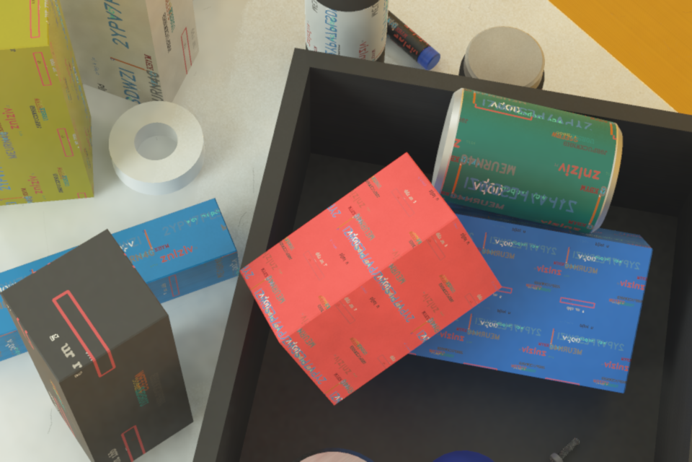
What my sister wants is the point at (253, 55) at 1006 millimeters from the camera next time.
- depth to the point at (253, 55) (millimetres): 1120
